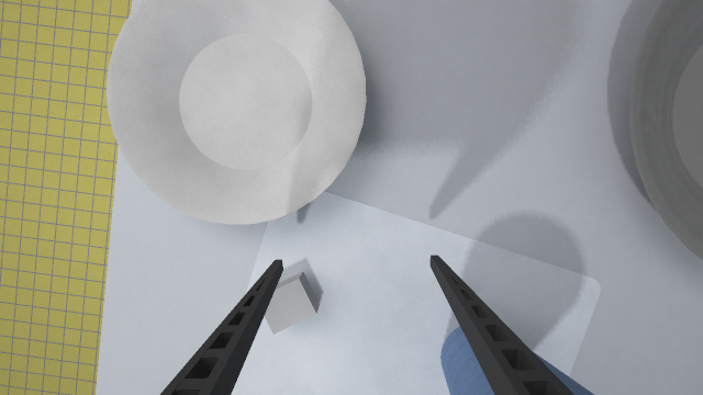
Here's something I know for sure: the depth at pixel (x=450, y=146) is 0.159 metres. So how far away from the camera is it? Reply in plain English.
0.159 metres.
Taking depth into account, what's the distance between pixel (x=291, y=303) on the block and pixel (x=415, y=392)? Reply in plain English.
It comes to 0.103 metres.
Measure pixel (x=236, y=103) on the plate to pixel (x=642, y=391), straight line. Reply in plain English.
Straight line: 0.322 metres.
